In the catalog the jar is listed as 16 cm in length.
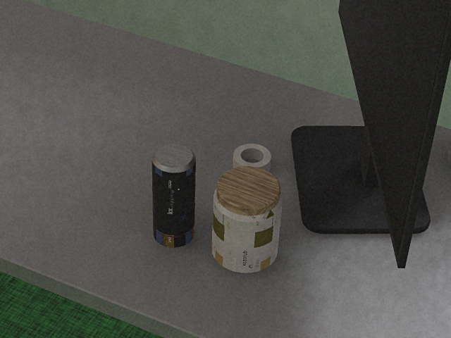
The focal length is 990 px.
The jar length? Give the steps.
Real size = 16.0 cm (from the question)
So the length is 16.0 cm.
